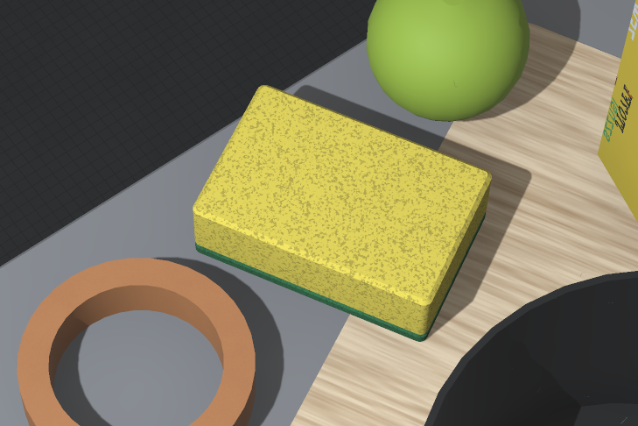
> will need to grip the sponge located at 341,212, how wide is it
81 mm
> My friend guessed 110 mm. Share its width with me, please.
81 mm
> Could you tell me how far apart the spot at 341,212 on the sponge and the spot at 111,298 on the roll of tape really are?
109 mm
